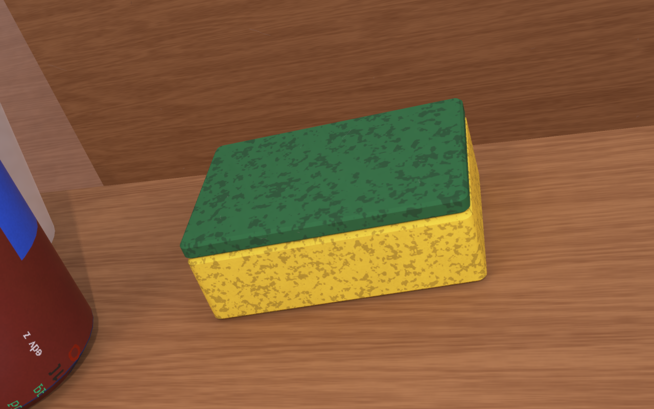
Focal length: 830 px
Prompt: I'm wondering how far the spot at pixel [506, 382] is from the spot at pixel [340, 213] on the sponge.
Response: Close to 0.07 metres.

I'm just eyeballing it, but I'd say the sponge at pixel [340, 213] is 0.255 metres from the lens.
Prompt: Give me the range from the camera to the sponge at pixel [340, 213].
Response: It's 0.257 metres away.

